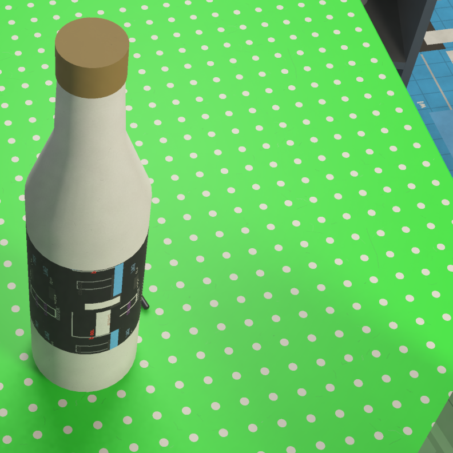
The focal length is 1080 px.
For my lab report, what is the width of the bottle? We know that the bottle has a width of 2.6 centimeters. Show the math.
Physical size ≈ 2.6 cm (from the question)
Answer: 2.6 cm
